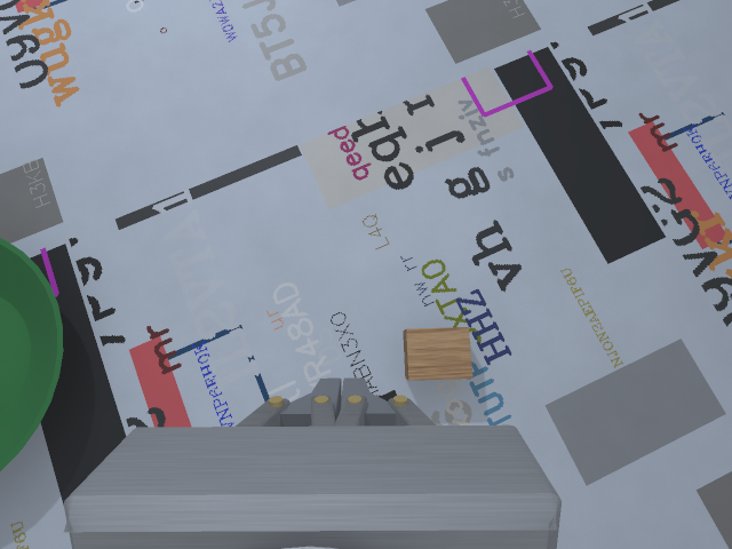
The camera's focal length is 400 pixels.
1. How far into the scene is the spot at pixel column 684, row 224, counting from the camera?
0.241m
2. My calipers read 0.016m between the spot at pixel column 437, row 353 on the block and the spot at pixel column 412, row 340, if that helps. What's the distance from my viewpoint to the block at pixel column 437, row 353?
0.226m
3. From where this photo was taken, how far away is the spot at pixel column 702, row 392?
0.241m
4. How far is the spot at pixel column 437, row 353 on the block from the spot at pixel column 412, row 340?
0.016m
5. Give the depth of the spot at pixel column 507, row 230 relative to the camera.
0.261m
